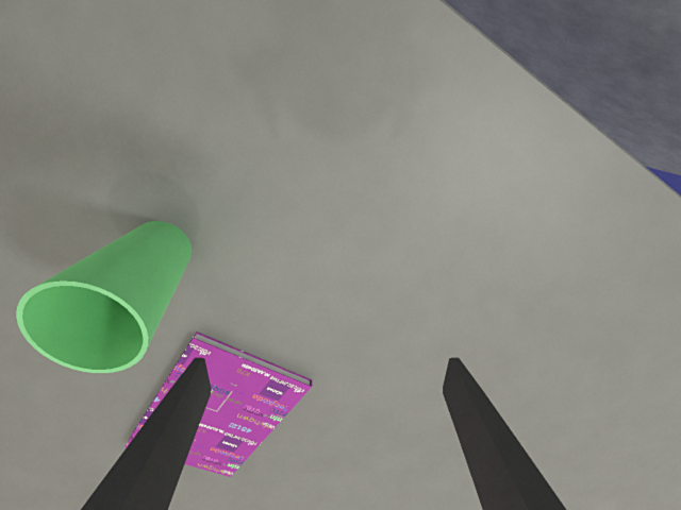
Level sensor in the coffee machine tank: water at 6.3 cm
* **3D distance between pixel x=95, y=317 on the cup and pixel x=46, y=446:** 33.1 cm.
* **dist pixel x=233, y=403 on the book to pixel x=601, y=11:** 81.4 cm.
